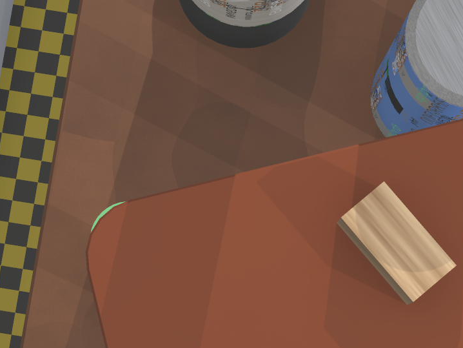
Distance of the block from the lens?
46.3 centimeters
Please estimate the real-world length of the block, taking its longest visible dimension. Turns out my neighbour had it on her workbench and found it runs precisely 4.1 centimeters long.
4.1 centimeters
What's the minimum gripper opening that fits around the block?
2.3 centimeters
